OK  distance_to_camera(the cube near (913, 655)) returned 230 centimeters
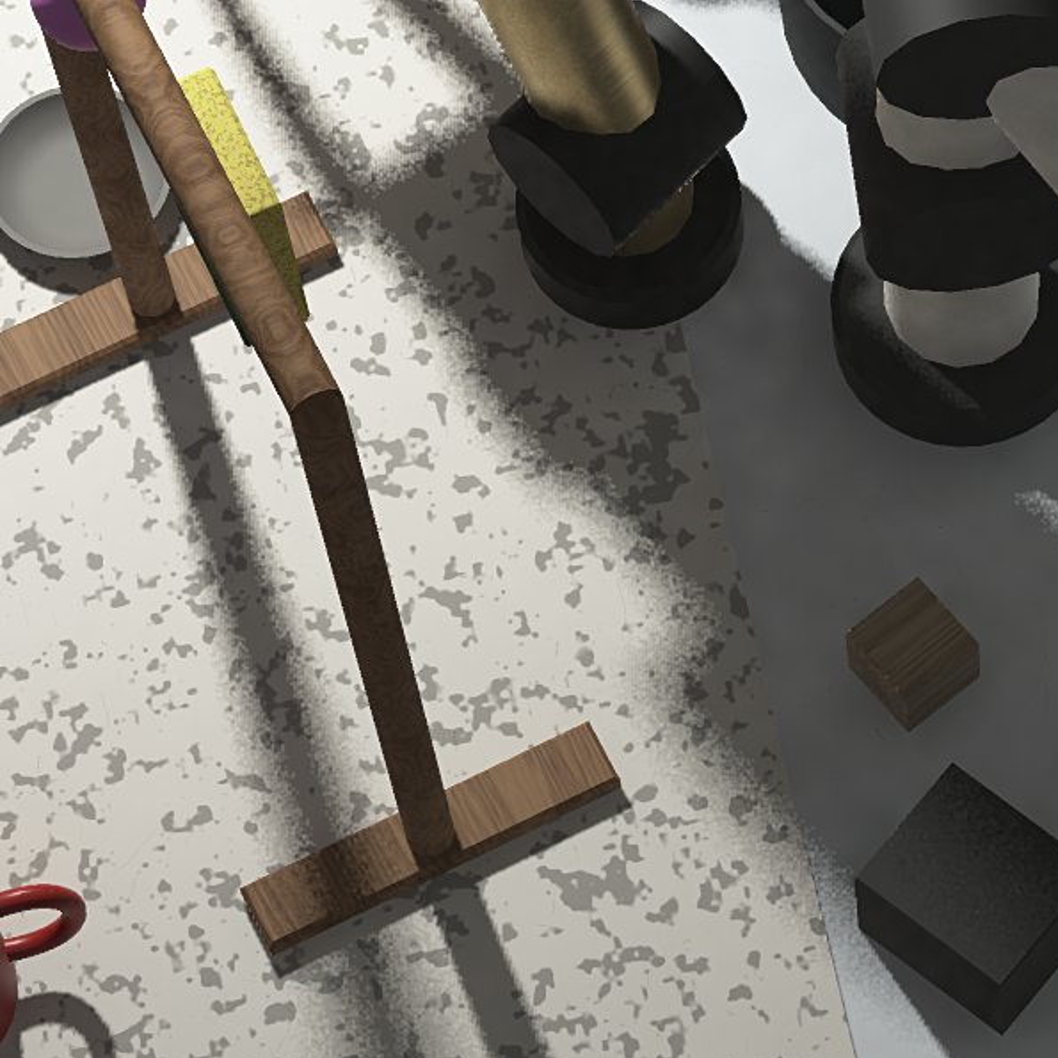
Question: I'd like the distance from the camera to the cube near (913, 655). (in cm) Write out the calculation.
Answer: Distance from the camera = 230.0 cm (as stated)
Answer: 230.0 cm
